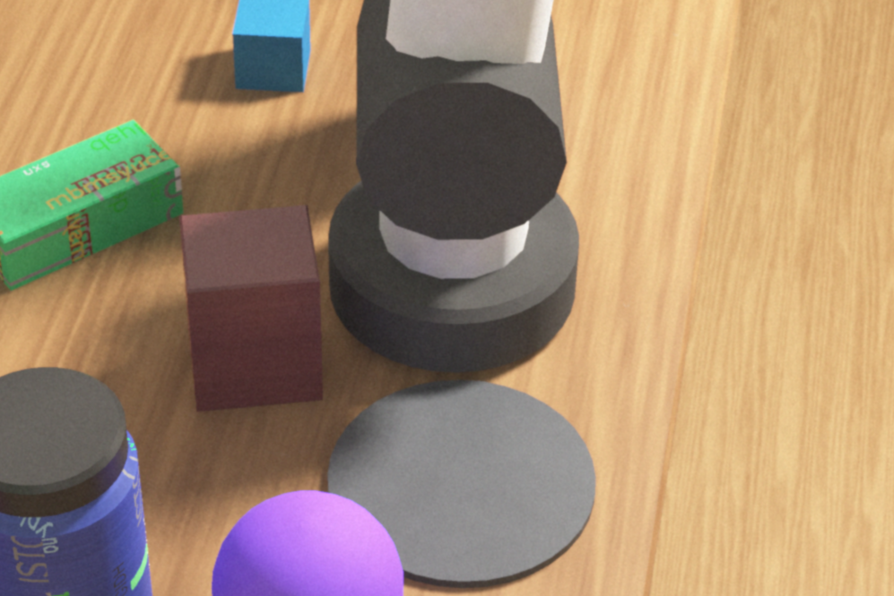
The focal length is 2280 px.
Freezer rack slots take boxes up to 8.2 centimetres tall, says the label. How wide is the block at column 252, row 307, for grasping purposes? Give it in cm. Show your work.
Depth ≈ 86.1 cm
Endpoints: (187, 313), (319, 302)
Apparent size = √((319 - 187)² + (313 - 302)²) = 132 px
Physical size = depth · apparent size / focal length = 86.1 · 132 / 2280 = 5.0 cm
